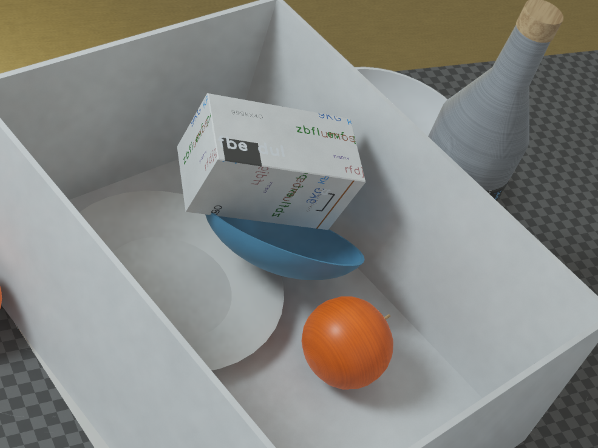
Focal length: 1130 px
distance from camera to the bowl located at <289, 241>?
999 mm.
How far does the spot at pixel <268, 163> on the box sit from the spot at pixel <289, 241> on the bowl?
146 mm.
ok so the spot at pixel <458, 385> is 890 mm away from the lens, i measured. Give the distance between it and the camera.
890 mm.
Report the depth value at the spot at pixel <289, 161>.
813 mm.
